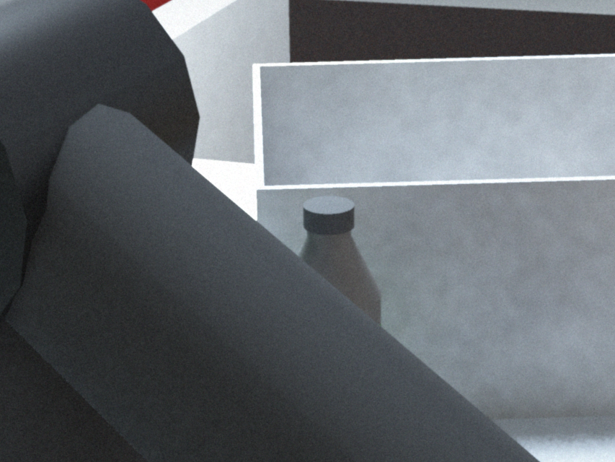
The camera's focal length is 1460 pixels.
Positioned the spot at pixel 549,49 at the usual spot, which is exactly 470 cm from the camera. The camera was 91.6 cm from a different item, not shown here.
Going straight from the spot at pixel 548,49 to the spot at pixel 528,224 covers 391 cm.
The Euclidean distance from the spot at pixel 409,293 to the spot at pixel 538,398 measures 11.2 cm.
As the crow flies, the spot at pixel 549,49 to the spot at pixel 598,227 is 390.2 cm.
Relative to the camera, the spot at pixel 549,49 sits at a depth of 470 cm.
